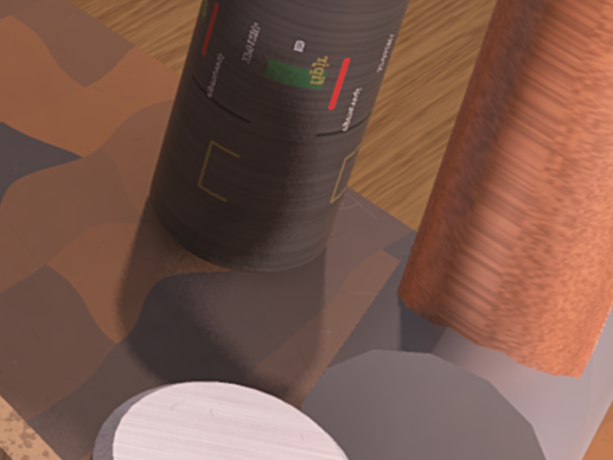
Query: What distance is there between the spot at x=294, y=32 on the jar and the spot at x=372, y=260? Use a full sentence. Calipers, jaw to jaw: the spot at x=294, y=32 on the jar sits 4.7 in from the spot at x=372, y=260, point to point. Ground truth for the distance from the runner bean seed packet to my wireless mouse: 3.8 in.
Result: A straight line from the spot at x=294, y=32 on the jar to the spot at x=372, y=260 would be 4.7 in long.
